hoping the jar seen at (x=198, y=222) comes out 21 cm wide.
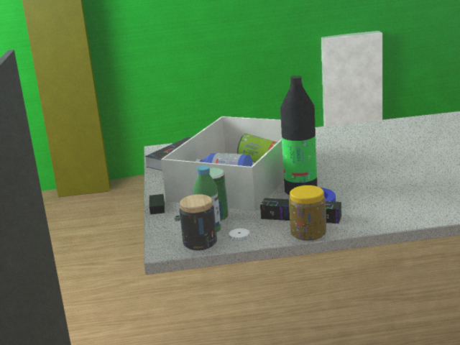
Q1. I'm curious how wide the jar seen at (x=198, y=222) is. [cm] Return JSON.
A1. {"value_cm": 8}

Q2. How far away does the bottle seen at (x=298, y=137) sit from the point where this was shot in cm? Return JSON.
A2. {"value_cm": 177}

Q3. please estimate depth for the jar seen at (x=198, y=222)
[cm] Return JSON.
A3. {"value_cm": 156}

